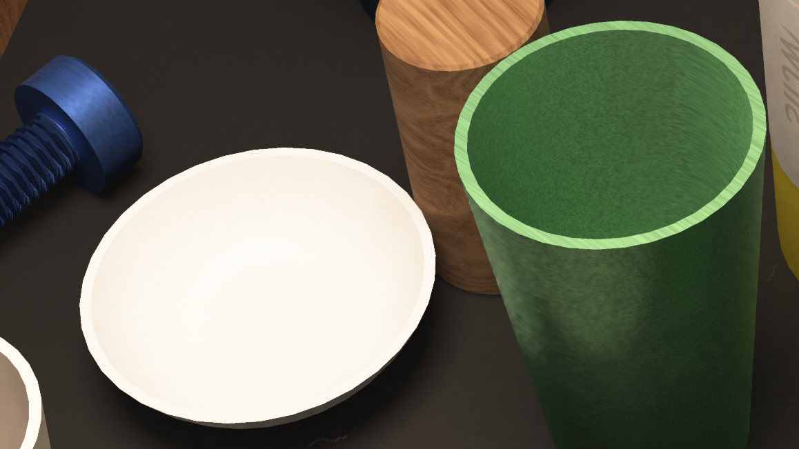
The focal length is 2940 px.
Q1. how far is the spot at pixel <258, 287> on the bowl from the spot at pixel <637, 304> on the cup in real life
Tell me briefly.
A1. Around 16.7 cm, point to point.

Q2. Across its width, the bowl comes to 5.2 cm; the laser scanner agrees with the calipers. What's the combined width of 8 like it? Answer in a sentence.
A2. Going by the figure you gave, it's 41.6 cm.

